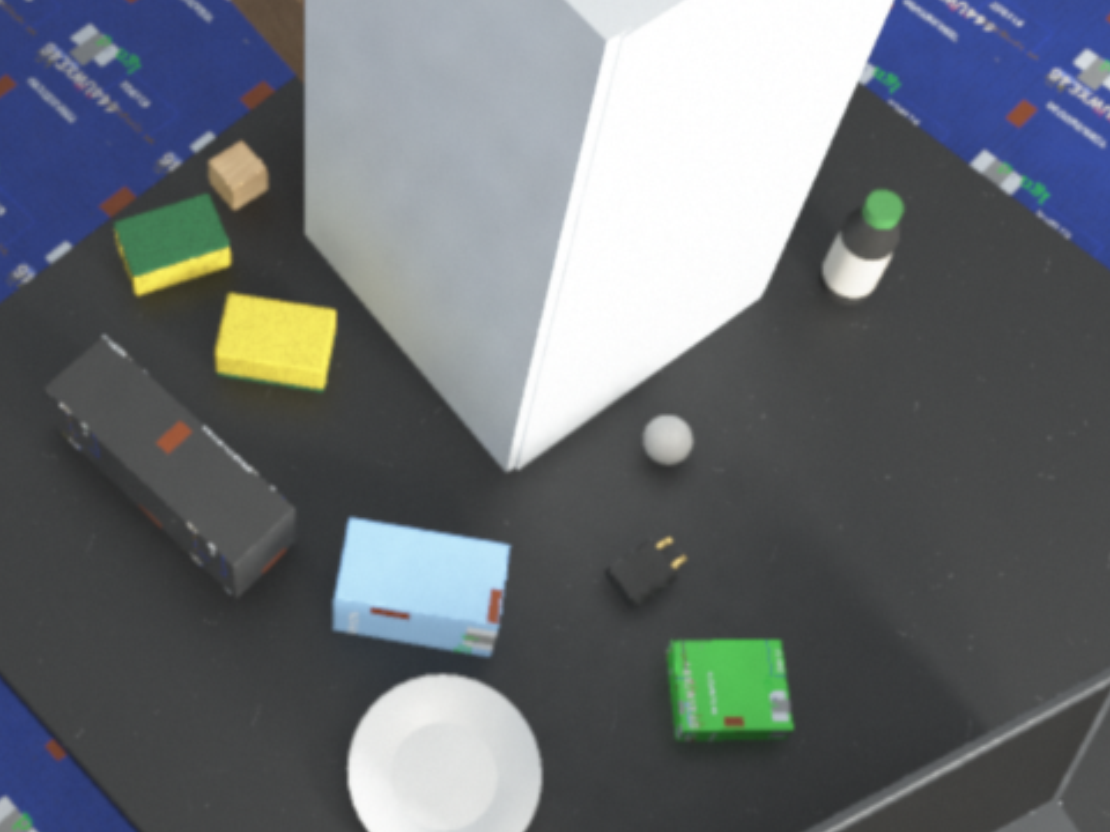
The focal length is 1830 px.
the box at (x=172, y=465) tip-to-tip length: 0.2 metres
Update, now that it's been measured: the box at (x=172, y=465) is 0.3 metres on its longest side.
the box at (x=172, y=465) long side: 0.3 metres
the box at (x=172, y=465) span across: 0.1 metres
